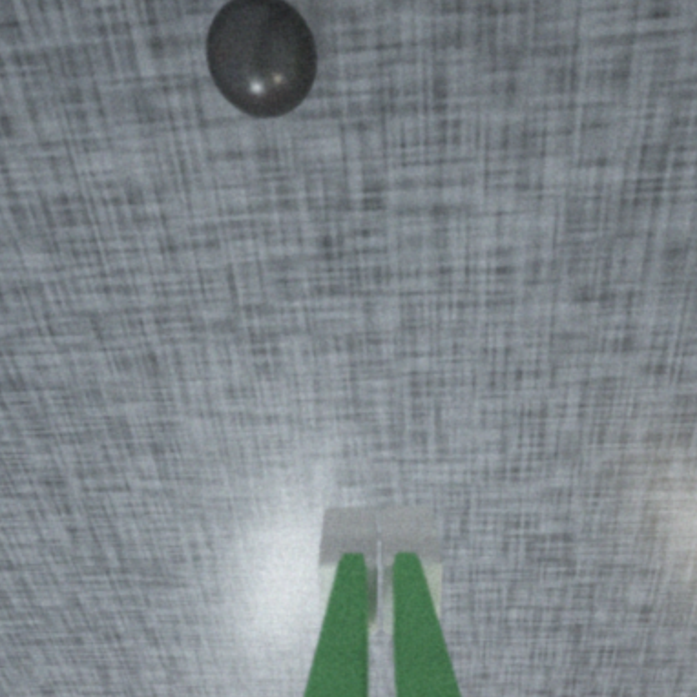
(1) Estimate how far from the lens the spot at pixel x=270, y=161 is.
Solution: 150 mm.
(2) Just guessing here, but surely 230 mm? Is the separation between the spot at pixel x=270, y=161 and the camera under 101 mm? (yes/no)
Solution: No.
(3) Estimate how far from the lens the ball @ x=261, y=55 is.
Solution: 116 mm.
